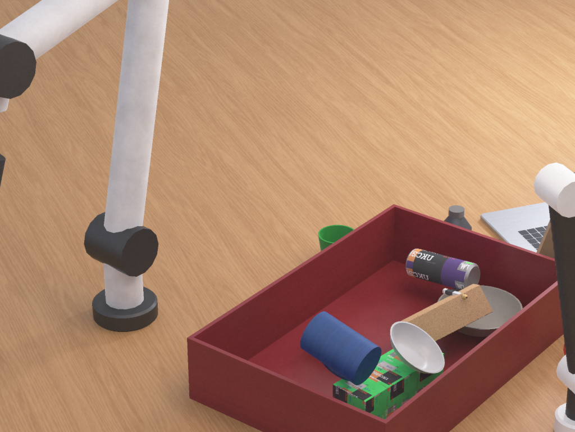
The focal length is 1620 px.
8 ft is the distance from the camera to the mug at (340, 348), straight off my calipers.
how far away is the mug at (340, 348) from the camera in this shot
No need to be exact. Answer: The mug at (340, 348) has a depth from the camera of 8 ft.
